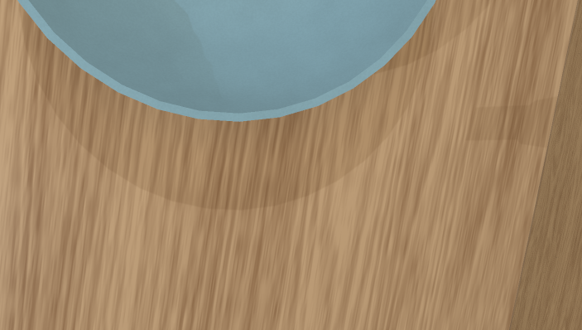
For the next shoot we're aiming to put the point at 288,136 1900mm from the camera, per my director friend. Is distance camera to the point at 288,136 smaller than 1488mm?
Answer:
yes
